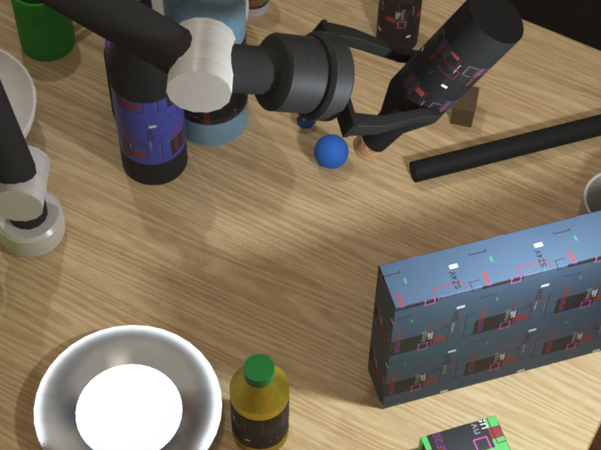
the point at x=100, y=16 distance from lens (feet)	4.1
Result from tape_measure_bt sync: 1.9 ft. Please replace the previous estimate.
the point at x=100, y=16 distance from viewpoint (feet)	1.9
